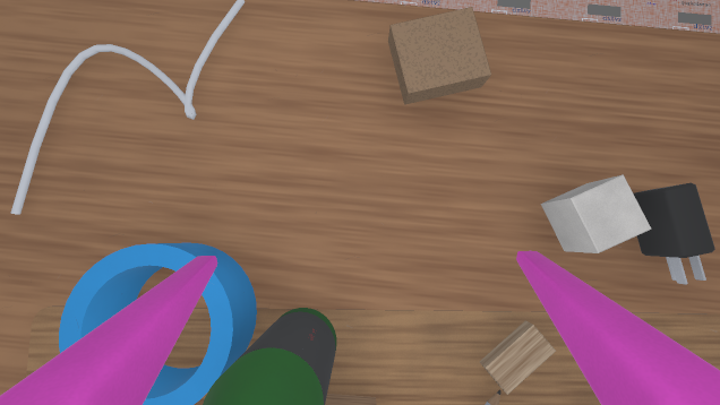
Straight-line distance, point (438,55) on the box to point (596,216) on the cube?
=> Roughly 15.1 cm.
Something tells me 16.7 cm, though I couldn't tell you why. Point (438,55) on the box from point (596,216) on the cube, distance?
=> About 15.1 cm.
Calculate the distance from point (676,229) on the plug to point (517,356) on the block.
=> The distance is about 13.1 cm.
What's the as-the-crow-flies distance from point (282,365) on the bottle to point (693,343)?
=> Roughly 29.4 cm in a straight line.
